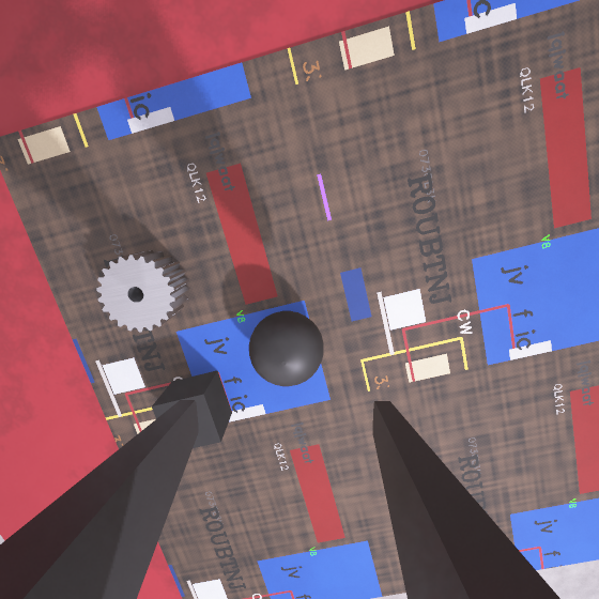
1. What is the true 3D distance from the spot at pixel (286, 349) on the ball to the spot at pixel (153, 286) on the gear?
7.4 centimetres
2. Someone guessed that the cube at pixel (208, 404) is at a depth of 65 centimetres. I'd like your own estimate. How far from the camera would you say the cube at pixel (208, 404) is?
19.2 centimetres
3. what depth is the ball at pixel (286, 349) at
17.3 centimetres
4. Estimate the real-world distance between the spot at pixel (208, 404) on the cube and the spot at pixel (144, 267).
7.8 centimetres
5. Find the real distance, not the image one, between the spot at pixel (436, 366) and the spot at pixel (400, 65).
16.2 centimetres
